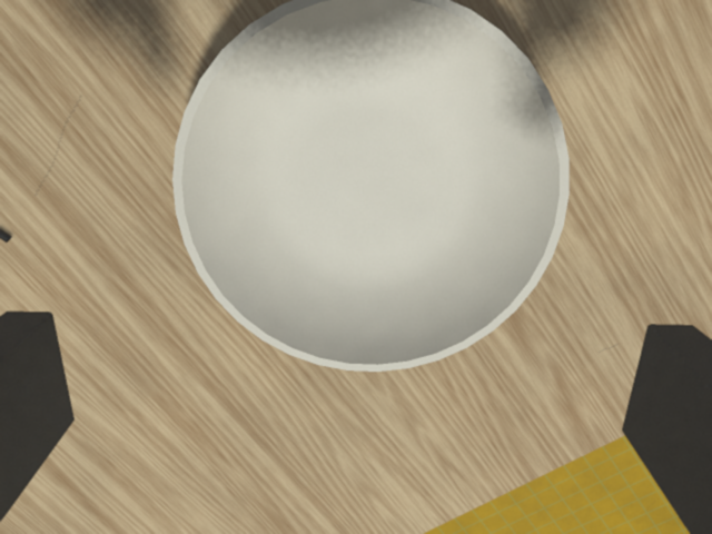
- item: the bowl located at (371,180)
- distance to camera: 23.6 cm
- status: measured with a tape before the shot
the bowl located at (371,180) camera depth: 23.6 cm
